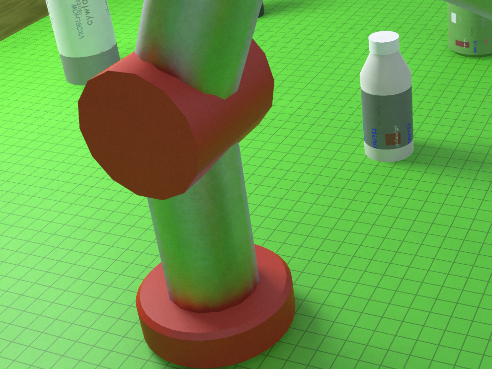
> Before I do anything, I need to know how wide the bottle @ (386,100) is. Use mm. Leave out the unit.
50
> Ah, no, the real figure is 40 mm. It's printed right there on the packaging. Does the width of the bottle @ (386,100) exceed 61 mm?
no
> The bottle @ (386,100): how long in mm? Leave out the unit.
107
